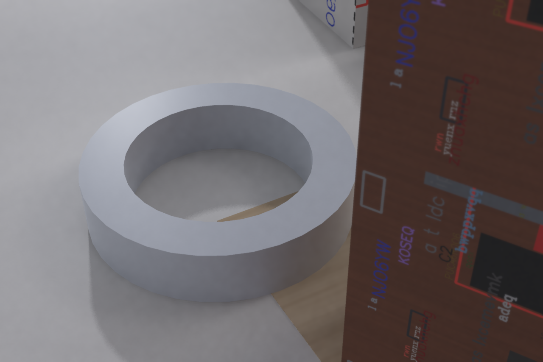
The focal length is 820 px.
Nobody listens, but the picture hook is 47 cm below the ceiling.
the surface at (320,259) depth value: 31 cm.
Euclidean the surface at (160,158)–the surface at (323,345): 12 cm.
